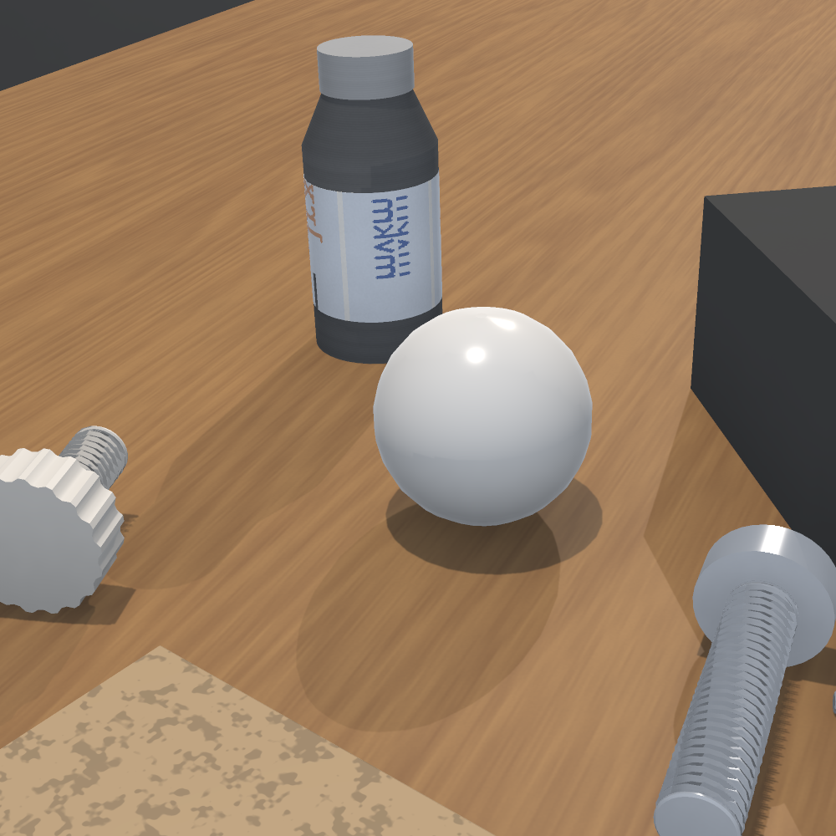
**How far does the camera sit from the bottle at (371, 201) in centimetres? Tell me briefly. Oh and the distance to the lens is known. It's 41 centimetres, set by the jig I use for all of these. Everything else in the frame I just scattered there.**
Using the given value, 41 centimetres.

